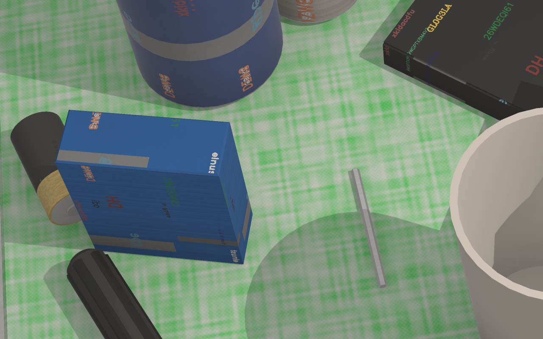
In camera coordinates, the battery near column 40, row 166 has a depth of 66.9 cm.
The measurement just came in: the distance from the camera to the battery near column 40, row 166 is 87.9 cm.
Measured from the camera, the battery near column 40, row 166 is 87.9 cm away.
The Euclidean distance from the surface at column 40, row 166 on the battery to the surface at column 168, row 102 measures 10 cm.
